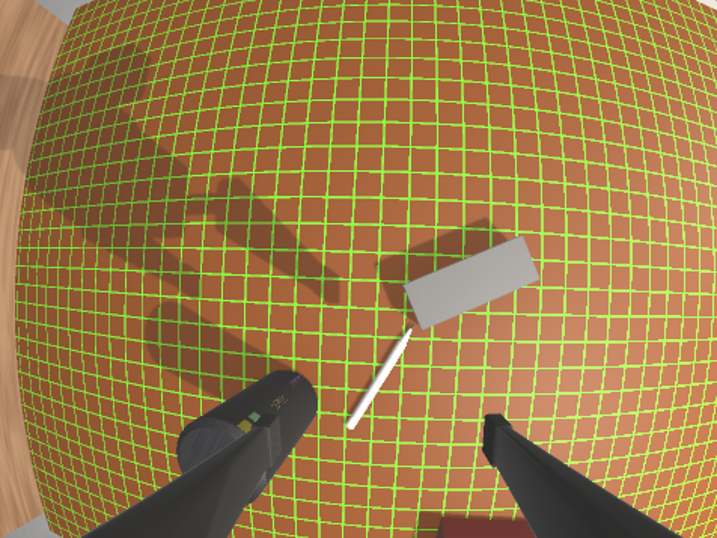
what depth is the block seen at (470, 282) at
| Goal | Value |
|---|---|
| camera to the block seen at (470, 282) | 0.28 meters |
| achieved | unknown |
Roughly 0.257 meters from the viewpoint.
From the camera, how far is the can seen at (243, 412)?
I'd estimate 0.195 meters.
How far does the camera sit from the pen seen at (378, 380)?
0.291 meters.
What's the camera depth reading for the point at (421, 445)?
Somewhere near 0.292 meters.
